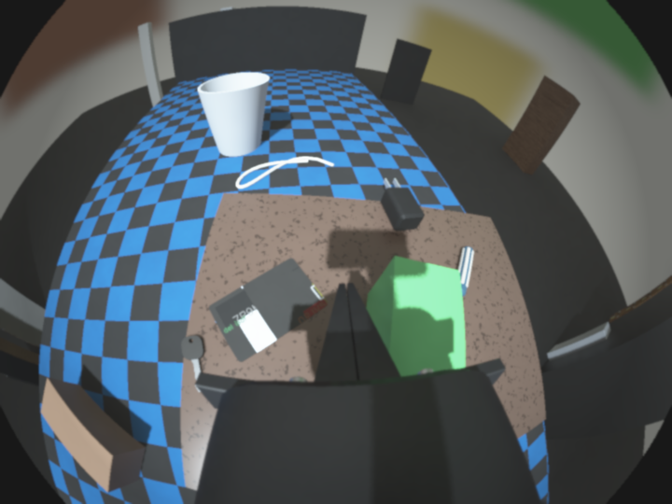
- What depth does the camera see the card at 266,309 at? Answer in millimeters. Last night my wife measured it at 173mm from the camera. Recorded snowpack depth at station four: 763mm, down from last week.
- The camera is 173mm from the card at 266,309.
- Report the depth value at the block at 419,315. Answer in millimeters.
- 122mm.
